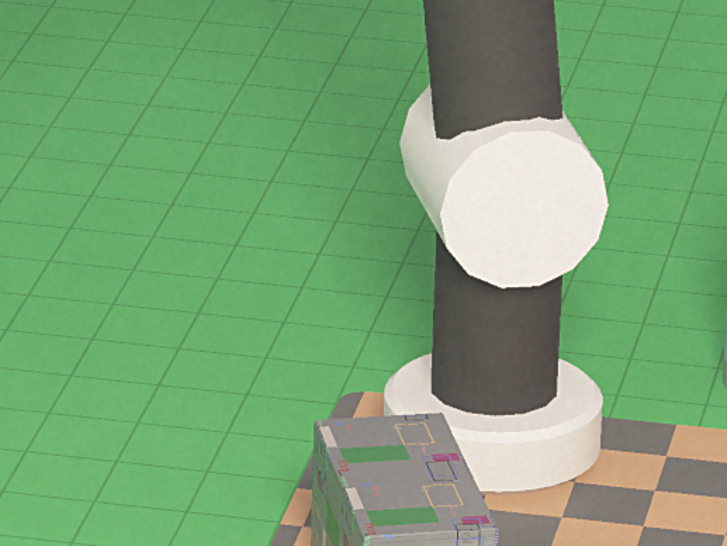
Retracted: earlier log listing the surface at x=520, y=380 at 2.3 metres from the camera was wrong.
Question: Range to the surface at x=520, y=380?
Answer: 2.71 metres

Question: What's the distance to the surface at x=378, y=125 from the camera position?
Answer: 3.15 metres

